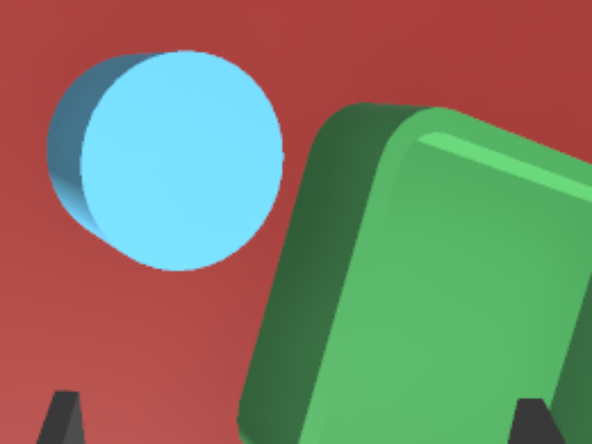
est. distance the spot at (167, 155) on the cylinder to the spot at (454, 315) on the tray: 0.149 m.
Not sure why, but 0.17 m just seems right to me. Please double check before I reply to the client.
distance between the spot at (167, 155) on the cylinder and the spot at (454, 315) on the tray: 0.149 m.
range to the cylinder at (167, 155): 0.176 m.
